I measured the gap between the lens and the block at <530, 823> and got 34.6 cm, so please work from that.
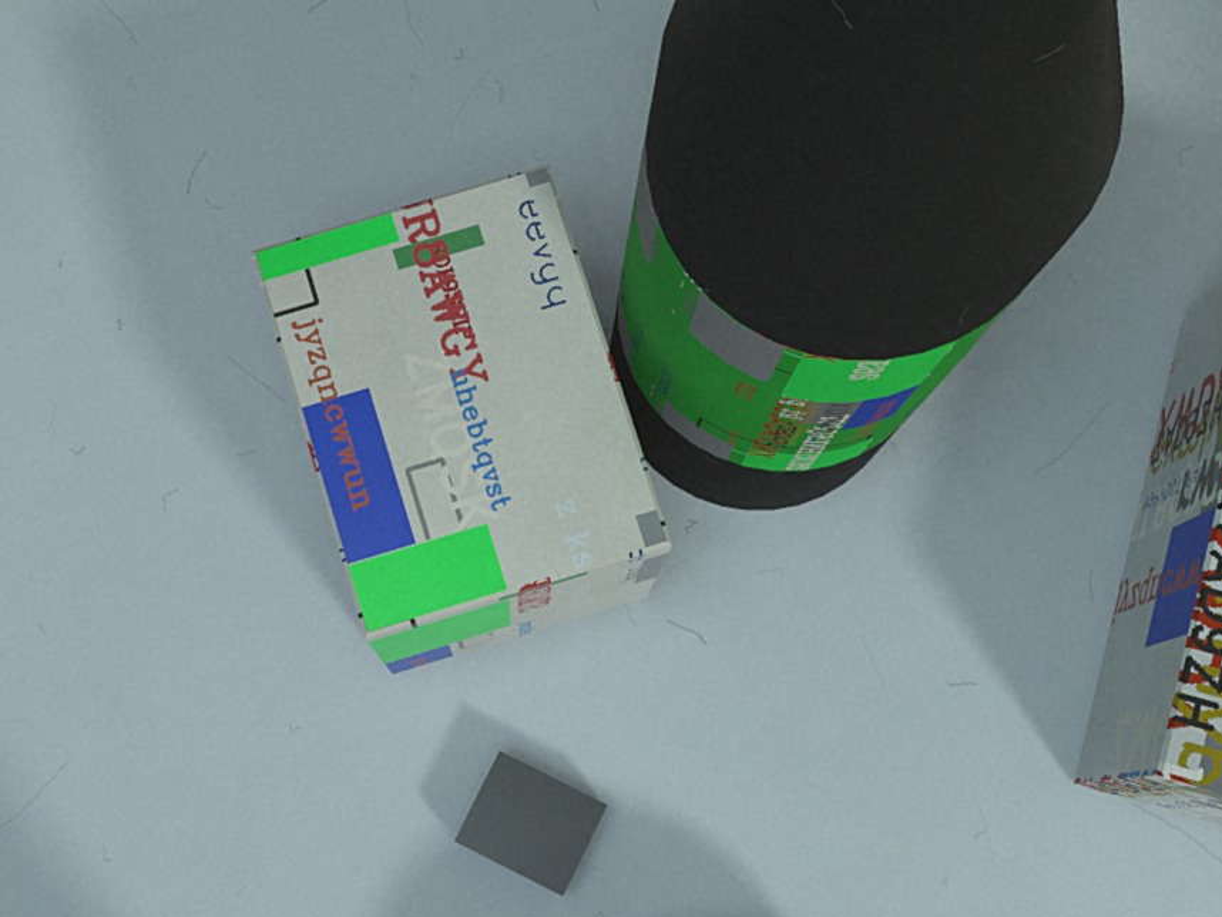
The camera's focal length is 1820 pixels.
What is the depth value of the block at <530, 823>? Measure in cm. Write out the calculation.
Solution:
Distance from the camera ≈ 34.6 cm (given)
Answer: 34.6 cm
